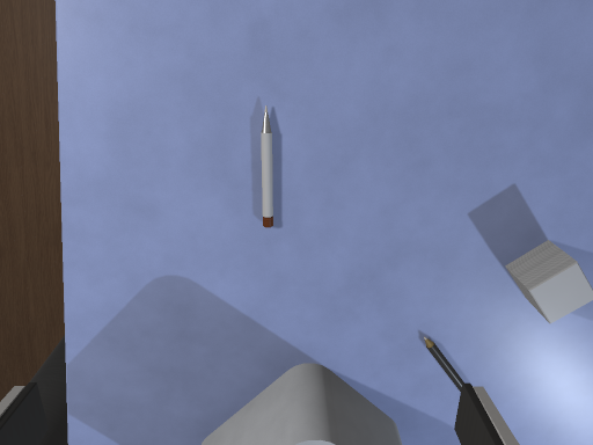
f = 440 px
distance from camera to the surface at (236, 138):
327 mm
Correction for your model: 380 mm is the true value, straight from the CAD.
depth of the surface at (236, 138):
380 mm
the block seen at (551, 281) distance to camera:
389 mm
